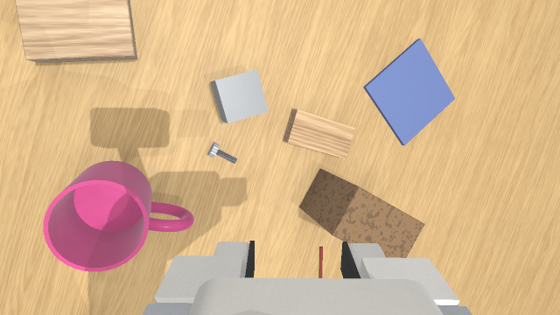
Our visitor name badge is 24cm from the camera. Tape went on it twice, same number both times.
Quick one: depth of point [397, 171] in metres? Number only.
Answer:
0.43
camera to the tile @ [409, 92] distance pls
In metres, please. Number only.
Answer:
0.411
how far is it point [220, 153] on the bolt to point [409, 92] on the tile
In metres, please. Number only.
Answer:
0.22
